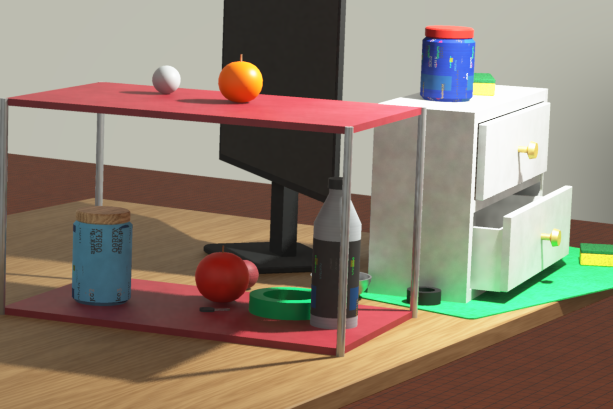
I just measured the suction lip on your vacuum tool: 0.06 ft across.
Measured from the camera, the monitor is 11.3 ft away.
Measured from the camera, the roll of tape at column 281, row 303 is 9.9 ft away.
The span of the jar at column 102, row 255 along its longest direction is 0.5 ft.
